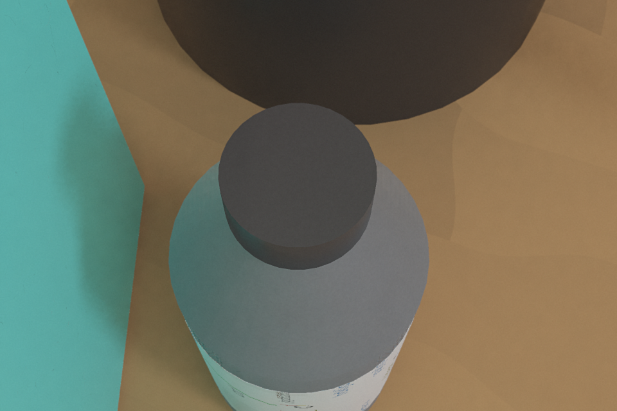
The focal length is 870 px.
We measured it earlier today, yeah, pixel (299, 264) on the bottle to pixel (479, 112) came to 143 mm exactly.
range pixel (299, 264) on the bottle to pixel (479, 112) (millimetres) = 143
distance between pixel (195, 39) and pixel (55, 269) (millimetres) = 102
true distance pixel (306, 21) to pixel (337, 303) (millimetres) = 90
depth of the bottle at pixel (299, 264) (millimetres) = 129
